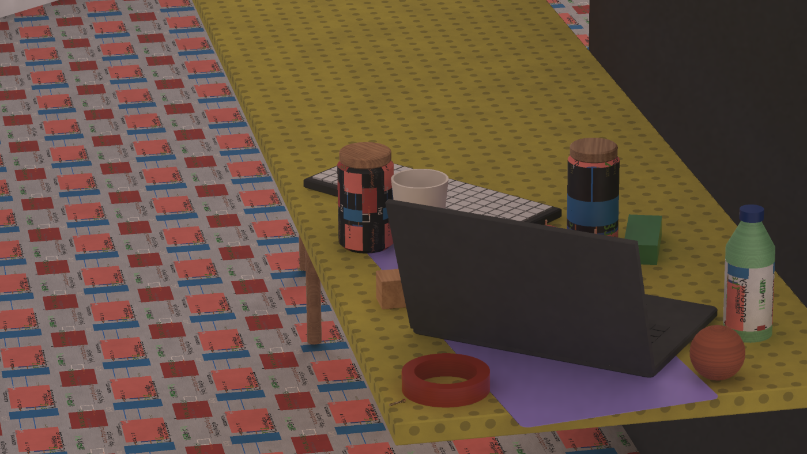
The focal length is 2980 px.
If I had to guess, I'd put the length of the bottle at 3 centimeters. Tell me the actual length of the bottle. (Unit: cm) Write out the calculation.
Depth ≈ 367.4 cm
Edge pixels: (747, 342), (751, 204)
Span in pixels = √((751 − 747)² + (342 − 204)²) = 138 px
Actual span = depth × span in pixels ÷ focal length = 367.4 × 138 ÷ 2980 = 17.0 cm
